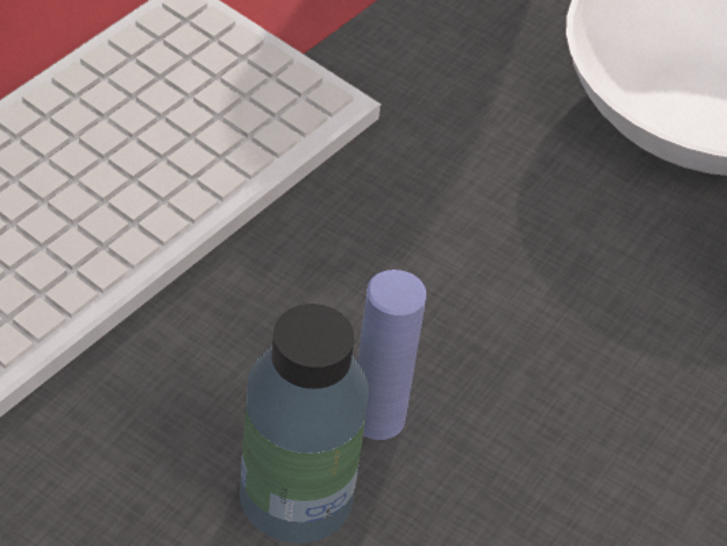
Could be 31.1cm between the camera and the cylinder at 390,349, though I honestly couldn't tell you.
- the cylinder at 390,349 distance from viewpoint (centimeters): 78.1
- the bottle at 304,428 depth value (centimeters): 73.6
